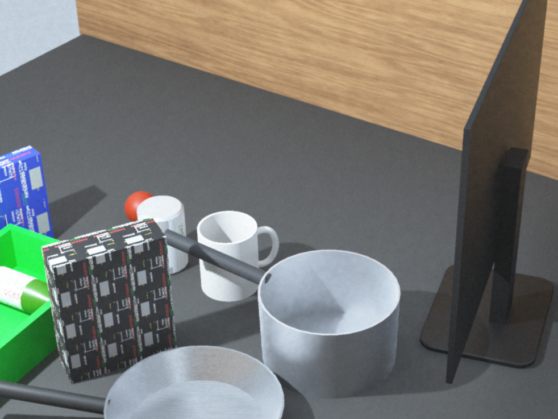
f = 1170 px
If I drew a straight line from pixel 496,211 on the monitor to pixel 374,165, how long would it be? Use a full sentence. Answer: Going straight from pixel 496,211 on the monitor to pixel 374,165 covers 56cm.
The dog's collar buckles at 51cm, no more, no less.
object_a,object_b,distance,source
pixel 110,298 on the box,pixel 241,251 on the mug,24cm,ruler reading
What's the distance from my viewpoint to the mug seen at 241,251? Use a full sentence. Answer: The camera sees the mug seen at 241,251 at a depth of 176cm.
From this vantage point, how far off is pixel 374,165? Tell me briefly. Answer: Measured from the camera, pixel 374,165 is 214cm away.
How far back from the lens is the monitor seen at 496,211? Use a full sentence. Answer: The camera is separated from the monitor seen at 496,211 by 161cm.
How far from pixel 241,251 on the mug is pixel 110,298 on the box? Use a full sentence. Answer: A straight line from pixel 110,298 on the box to pixel 241,251 on the mug would be 24cm long.
